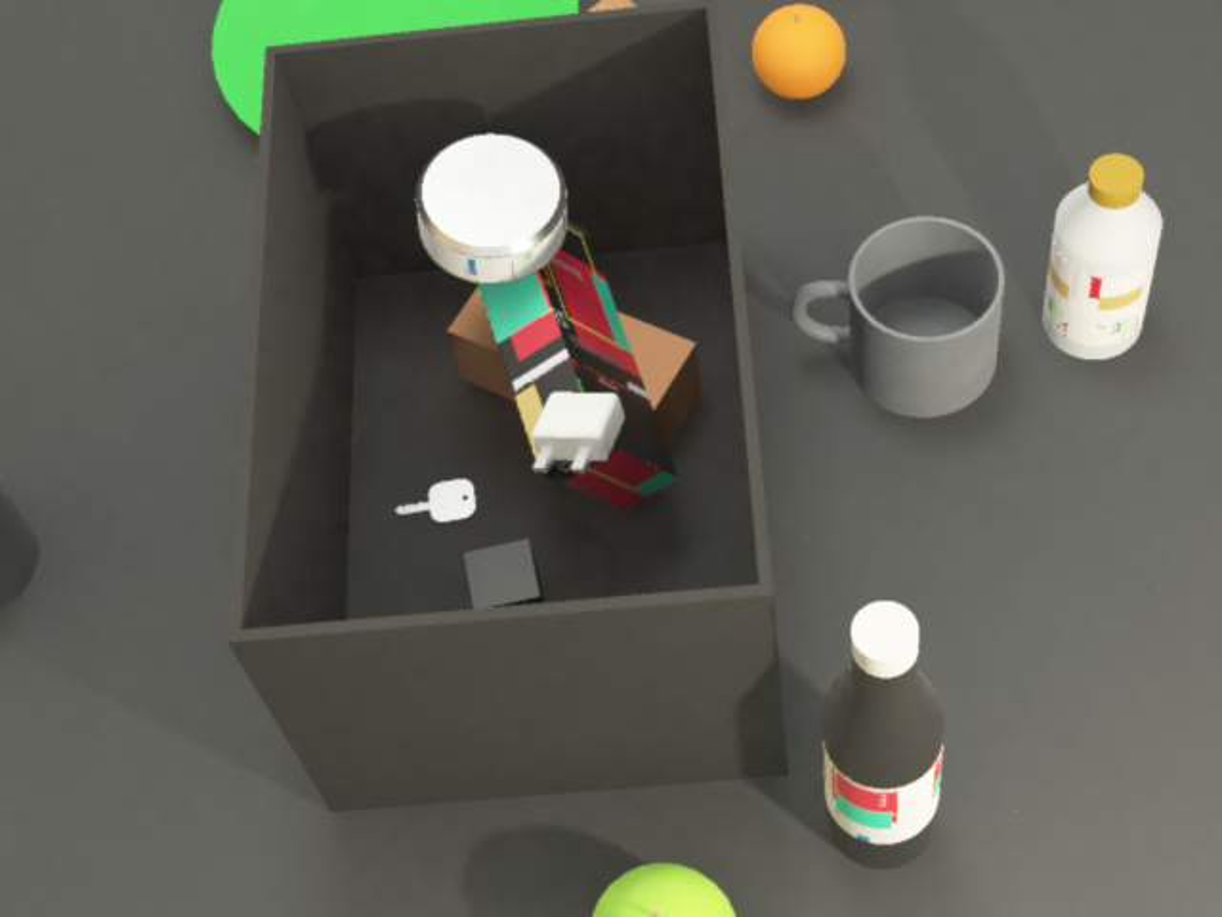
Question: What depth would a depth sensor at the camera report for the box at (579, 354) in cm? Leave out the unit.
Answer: 113.8

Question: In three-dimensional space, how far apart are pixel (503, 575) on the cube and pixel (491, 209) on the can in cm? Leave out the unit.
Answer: 21.1

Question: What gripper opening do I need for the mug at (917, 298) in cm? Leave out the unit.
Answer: 11.1

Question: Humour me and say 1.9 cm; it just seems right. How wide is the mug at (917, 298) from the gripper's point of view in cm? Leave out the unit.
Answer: 11.1

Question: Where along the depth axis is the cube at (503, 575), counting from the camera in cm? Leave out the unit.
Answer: 116.3

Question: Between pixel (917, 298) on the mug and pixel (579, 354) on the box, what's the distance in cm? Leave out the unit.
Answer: 25.8

